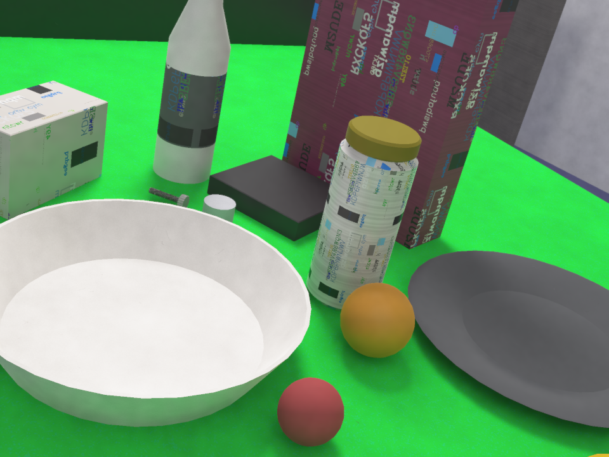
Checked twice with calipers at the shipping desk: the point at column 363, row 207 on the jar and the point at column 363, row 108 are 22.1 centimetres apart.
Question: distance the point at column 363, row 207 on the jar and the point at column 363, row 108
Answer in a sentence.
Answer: The direct distance between the point at column 363, row 207 on the jar and the point at column 363, row 108 works out to 22.1 centimetres.

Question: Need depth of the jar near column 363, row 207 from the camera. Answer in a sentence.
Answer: The distance from the camera to the jar near column 363, row 207 is 64.3 centimetres.

